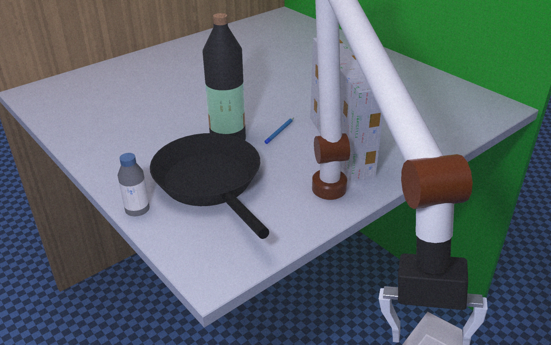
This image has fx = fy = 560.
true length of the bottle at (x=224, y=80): 0.28 metres
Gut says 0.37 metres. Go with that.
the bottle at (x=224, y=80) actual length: 0.28 metres
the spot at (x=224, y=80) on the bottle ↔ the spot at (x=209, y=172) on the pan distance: 0.21 metres
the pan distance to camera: 1.26 metres
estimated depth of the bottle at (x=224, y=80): 1.25 metres
